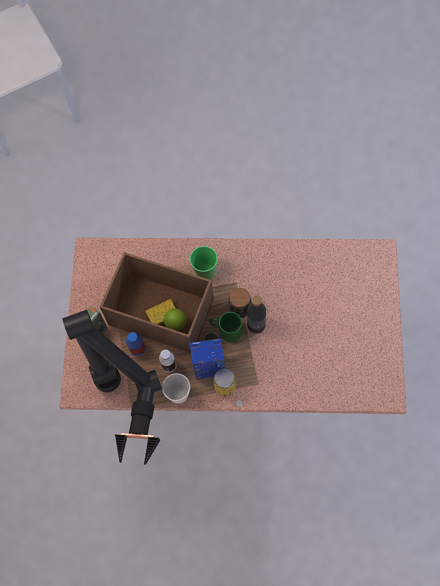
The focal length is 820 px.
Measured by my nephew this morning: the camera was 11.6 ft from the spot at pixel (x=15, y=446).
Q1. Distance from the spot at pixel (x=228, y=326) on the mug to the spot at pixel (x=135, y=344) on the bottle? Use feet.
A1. About 1.1 ft.

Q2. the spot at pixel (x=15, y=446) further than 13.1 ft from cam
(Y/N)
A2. N.

